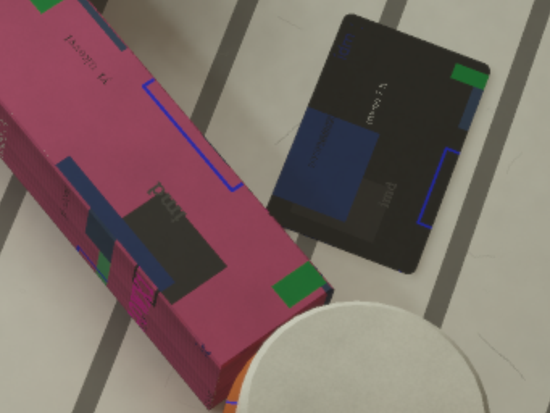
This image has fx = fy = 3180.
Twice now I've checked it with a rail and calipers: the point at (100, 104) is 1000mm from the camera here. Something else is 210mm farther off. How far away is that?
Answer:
1210mm.
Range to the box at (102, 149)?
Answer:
About 993mm.
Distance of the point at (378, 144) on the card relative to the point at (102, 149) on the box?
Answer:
About 102mm.
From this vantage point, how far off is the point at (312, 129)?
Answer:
About 1045mm.
